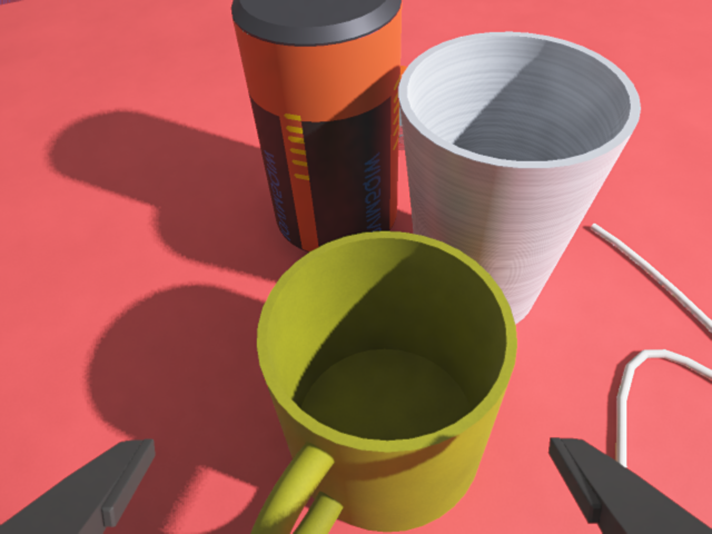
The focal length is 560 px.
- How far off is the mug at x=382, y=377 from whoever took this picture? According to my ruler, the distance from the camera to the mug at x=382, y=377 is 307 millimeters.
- 307 millimeters.
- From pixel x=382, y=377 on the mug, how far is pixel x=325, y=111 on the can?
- 144 millimeters.
